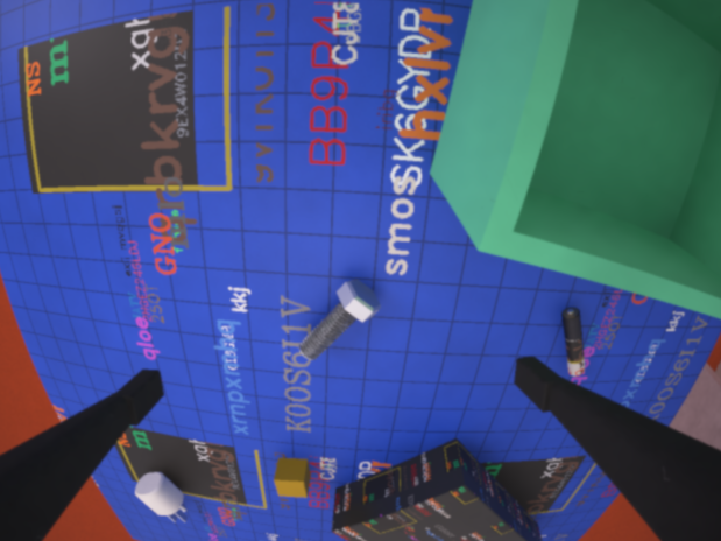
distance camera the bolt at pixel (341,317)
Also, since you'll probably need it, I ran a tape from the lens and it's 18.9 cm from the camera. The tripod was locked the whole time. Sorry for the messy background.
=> 18.9 cm
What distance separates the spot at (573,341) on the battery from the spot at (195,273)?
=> 20.6 cm
